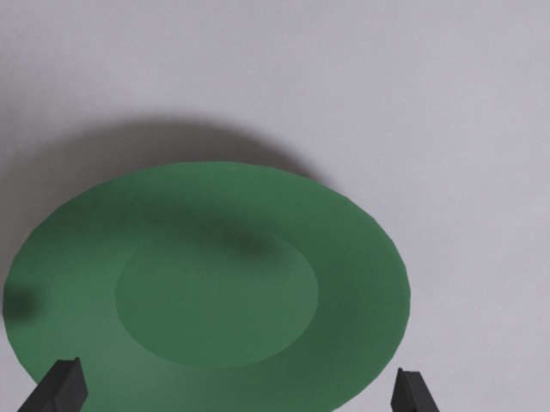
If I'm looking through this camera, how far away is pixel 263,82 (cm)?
12.7 centimeters
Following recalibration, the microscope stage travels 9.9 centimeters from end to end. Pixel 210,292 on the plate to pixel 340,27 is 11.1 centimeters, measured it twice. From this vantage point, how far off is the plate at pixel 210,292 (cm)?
16.7 centimeters
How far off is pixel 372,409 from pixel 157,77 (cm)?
21.3 centimeters
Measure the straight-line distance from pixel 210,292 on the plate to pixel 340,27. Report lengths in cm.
11.1 centimeters
